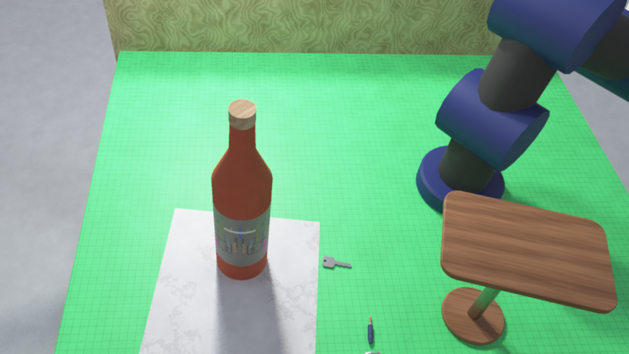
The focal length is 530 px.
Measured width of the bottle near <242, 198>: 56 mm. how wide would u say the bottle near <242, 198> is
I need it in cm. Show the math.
True size = 5.6 cm, as given
There's nothing to calculate: the width is 5.6 cm.
